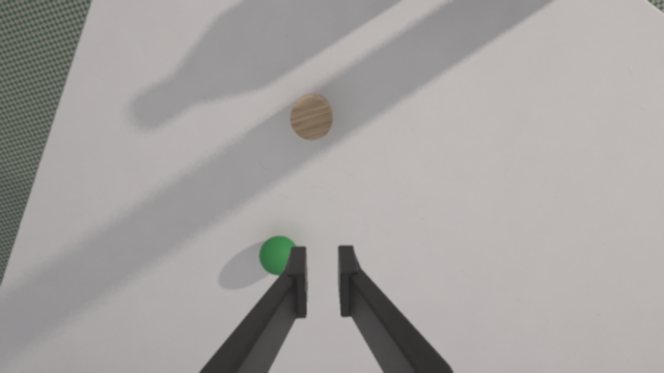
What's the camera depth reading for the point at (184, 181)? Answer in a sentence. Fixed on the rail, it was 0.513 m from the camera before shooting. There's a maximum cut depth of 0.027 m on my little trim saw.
The point at (184, 181) has a depth from the camera of 0.513 m.

